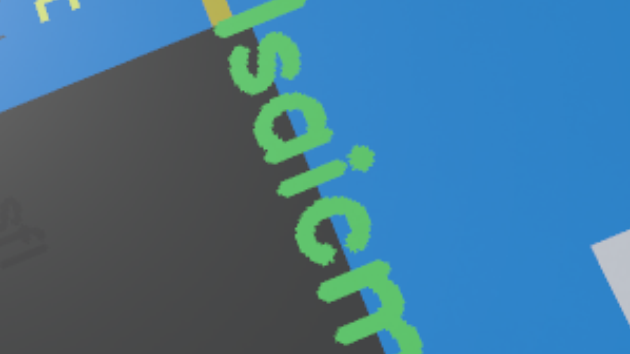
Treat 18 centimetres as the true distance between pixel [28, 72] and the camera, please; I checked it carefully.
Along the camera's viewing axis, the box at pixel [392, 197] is 16 centimetres out.
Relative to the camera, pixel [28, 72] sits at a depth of 18 centimetres.
